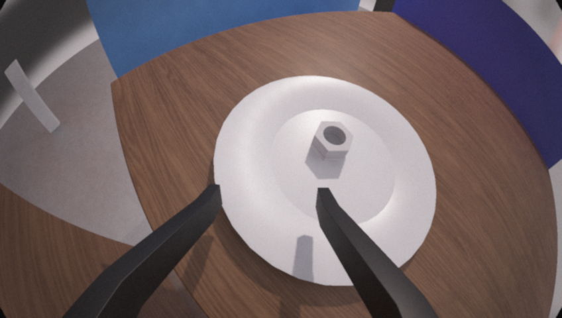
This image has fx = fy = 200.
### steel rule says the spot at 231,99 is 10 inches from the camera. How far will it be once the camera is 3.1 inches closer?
6.9 inches

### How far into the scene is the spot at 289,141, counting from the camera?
8.6 inches

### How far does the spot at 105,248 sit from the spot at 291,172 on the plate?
31.9 inches

